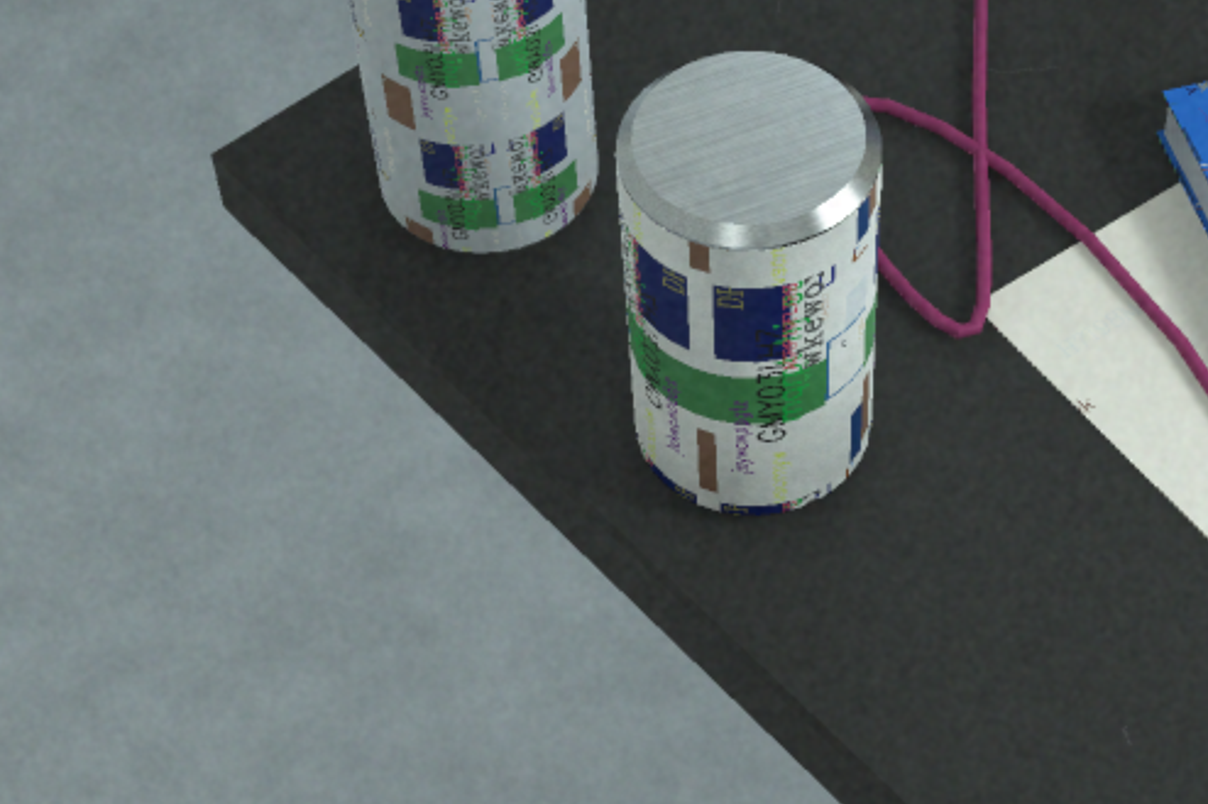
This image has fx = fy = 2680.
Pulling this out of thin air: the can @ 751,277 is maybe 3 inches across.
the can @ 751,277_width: 2.5 inches
